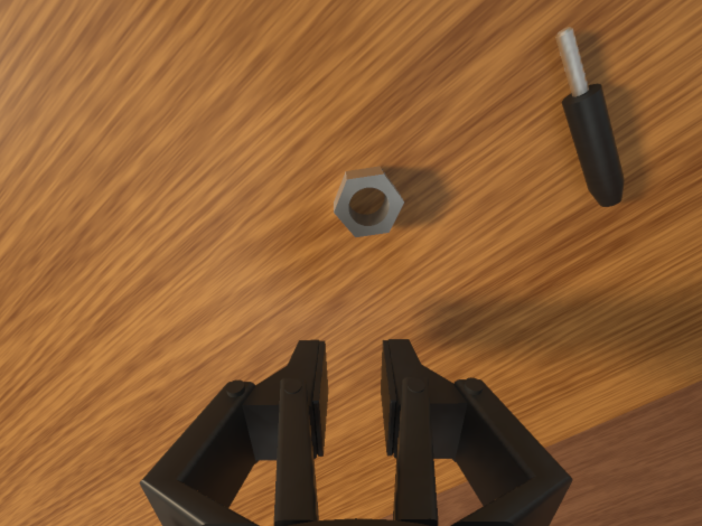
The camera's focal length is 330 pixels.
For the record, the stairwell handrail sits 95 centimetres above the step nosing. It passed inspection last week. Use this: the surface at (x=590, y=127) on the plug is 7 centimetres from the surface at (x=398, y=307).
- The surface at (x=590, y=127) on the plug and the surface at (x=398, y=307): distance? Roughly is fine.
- The stated value is 7 centimetres.
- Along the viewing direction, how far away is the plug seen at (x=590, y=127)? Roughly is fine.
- Depth: 8 centimetres.
